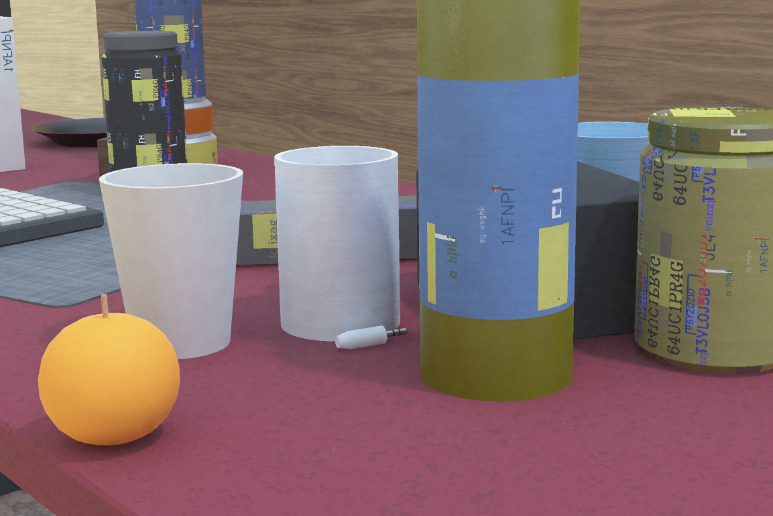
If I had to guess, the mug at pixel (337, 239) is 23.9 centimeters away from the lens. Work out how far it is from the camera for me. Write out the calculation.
True size: about 6.7 cm
Endpoints: (277, 245), (398, 241)
Size in pixels = sqrt((398 - 277)^2 + (245 - 241)^2) = 121 px
Focal length: about 1150 px
Depth = focal length * true size / size in pixels = 1150 * 6.7 / 121 = 63.7 cm
